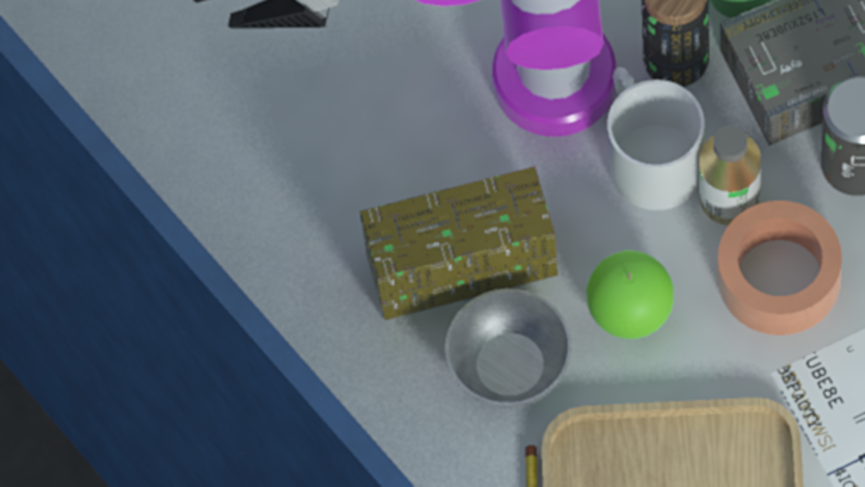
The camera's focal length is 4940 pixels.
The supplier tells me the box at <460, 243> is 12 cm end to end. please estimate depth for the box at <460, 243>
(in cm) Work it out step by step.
Physical span = 12.0 cm (given)
Edges: (371, 266), (550, 219)
Span in the image = sqrt((550 - 371)^2 + (266 - 219)^2) = 185 px
Depth = focal length * physical span / span in the image = 4940 * 12.0 / 185 = 320.4 cm
